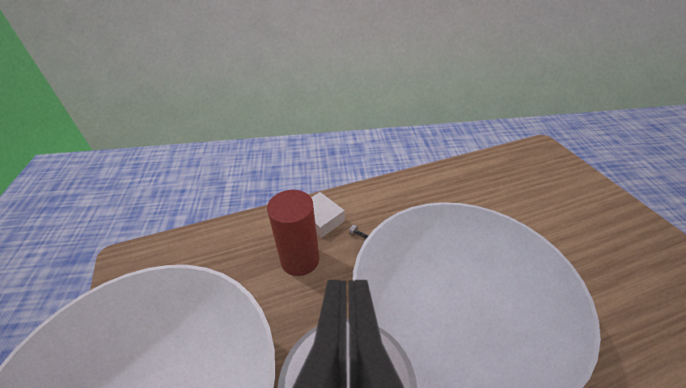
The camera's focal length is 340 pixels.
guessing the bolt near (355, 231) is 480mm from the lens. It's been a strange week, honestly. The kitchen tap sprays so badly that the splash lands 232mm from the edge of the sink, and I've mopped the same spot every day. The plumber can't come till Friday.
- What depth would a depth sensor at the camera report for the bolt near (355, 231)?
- 373mm
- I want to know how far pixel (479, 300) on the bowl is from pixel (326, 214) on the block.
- 173mm
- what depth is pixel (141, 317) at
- 283mm
